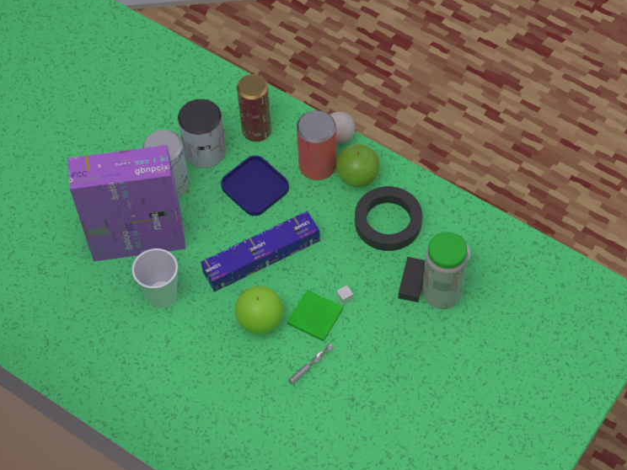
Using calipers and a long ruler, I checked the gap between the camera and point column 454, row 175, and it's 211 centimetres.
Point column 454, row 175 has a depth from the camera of 211 centimetres.
